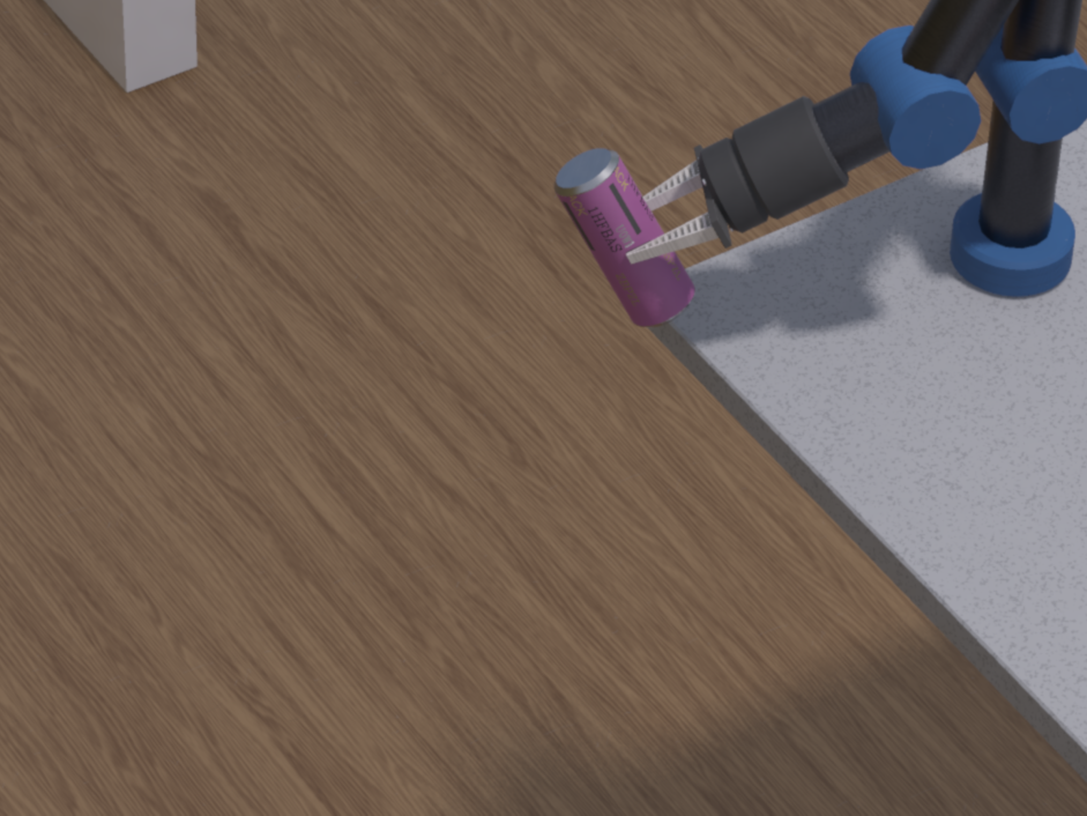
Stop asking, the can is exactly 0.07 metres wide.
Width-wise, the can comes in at 0.07 metres.
